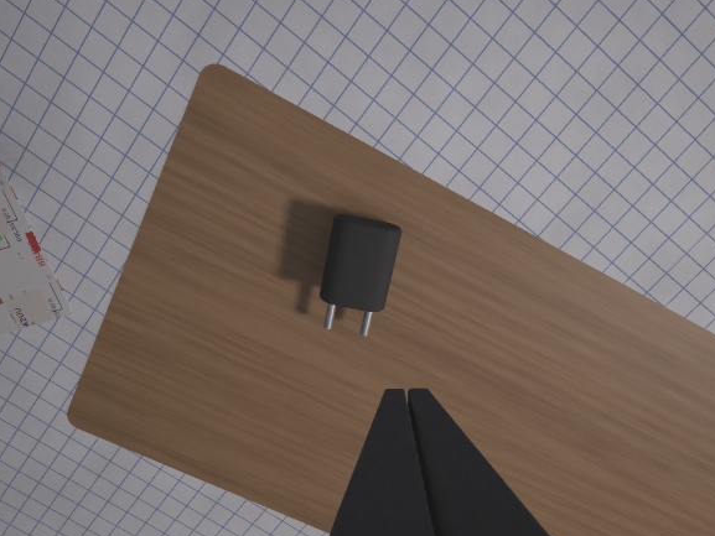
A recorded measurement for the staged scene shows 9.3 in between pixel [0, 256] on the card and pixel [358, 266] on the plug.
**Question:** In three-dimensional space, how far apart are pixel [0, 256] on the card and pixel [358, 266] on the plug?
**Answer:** 9.3 in

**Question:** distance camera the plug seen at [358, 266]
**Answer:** Depth: 9.9 in.

